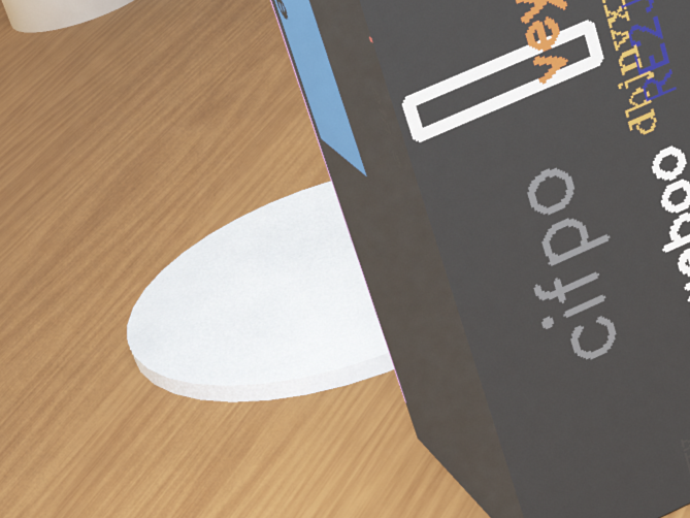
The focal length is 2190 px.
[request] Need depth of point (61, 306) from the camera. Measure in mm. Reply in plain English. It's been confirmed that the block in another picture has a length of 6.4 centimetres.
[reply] Relative to the camera, point (61, 306) sits at a depth of 527 mm.
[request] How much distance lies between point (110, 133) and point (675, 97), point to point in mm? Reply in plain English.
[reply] Point (110, 133) and point (675, 97) are 308 mm apart.
